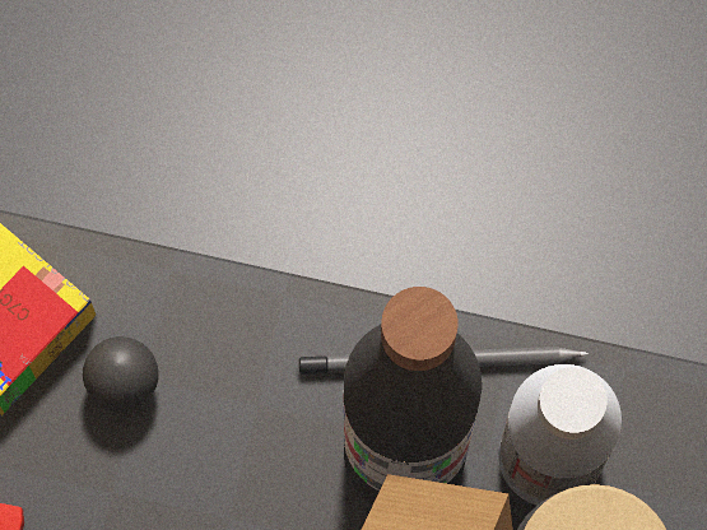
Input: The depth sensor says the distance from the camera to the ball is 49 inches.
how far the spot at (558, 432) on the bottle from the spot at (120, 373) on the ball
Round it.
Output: About 10 inches.
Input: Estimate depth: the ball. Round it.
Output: 49 inches.
